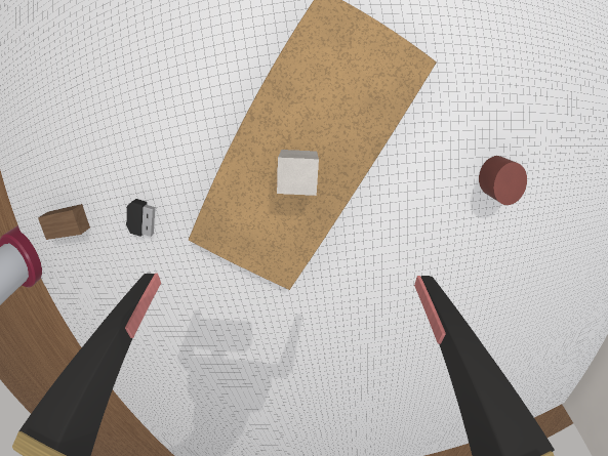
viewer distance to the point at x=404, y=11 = 8 inches.
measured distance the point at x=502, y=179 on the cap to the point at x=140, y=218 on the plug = 14 inches.
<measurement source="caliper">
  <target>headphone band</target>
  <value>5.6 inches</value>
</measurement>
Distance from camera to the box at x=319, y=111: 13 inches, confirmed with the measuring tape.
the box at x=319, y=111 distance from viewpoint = 13 inches.
